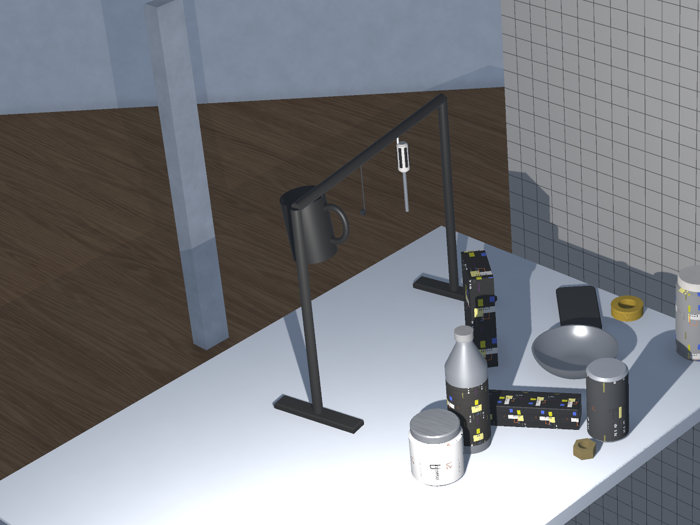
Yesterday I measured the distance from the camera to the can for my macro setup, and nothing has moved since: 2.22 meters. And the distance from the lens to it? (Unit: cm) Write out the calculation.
Distance = 222.0 cm (as stated)
Answer: 222.0 cm
